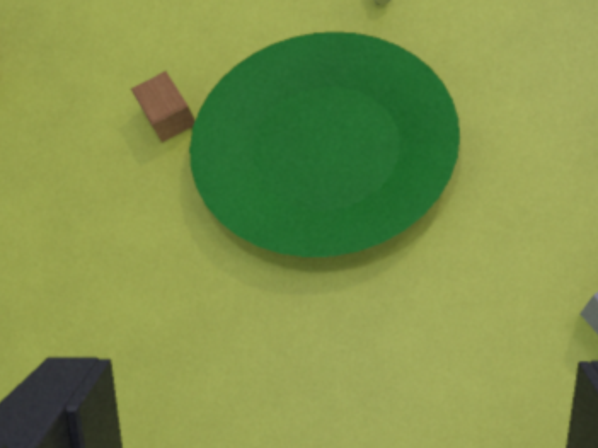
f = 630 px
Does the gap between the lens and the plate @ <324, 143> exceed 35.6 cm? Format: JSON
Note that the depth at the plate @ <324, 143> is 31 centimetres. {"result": false}
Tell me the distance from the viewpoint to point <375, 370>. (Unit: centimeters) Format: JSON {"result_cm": 25.9}
